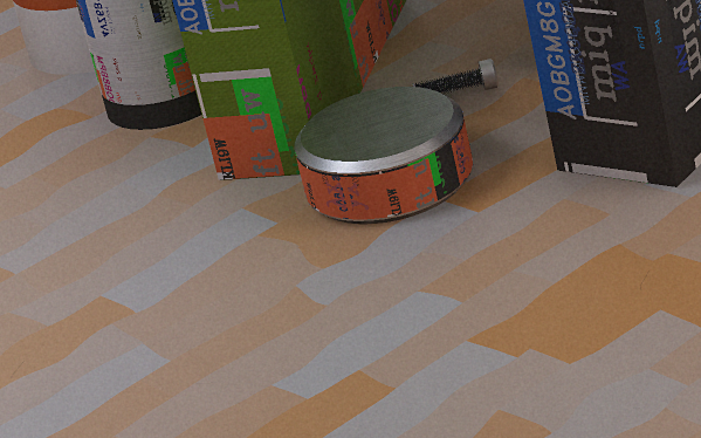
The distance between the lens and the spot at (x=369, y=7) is 1.67 metres.
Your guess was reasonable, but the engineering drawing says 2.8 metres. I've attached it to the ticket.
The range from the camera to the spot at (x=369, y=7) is 2.8 metres.
